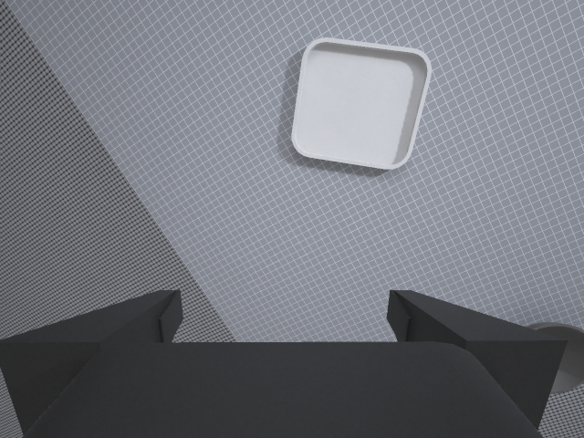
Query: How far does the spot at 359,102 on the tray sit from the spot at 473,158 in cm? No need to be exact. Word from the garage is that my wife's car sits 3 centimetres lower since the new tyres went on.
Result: 14 centimetres.
